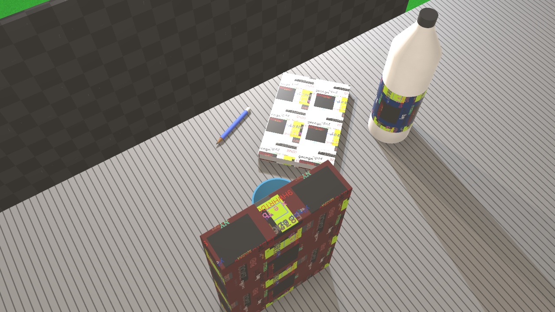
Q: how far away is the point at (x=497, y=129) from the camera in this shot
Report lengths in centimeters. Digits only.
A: 104.8
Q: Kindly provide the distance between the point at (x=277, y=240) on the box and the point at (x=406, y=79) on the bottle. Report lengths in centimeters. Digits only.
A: 41.1
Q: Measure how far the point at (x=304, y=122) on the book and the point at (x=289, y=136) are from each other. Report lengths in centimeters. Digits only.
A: 4.8
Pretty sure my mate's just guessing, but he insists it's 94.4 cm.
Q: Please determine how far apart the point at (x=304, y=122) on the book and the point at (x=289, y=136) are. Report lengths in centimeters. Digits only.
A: 4.8
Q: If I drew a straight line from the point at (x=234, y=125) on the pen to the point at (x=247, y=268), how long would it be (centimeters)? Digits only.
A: 46.4
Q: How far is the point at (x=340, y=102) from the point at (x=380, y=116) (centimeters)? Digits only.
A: 11.3
